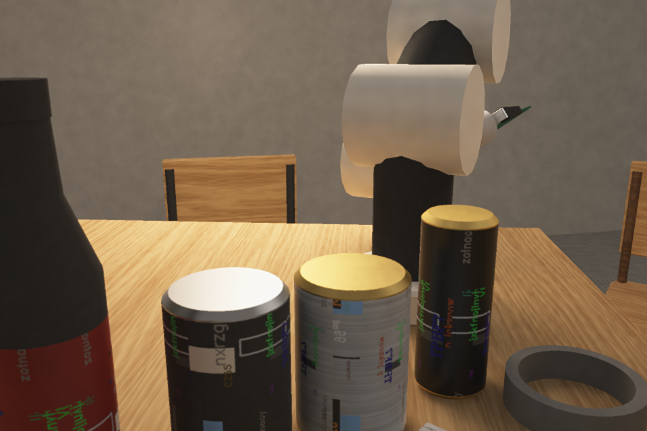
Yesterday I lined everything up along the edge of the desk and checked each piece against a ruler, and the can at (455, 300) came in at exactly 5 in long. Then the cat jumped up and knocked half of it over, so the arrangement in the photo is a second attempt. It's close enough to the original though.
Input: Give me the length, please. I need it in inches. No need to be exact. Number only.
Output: 5
